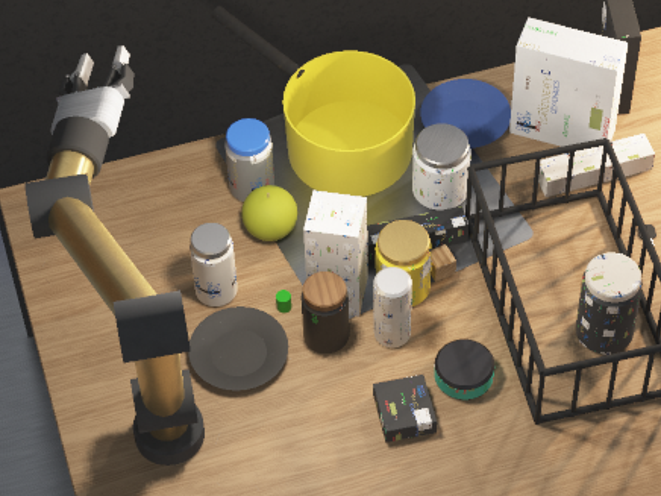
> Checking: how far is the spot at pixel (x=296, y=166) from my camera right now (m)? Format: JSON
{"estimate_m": 3.01}
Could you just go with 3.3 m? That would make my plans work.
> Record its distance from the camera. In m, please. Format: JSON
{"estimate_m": 3.01}
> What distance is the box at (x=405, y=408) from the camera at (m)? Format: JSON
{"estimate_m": 2.75}
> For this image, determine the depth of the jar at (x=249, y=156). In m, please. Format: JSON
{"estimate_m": 2.91}
